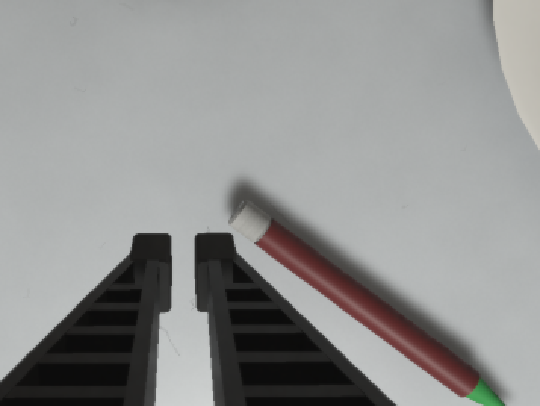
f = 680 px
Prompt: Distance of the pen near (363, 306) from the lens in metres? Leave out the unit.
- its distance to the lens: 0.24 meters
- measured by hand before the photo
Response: 0.24

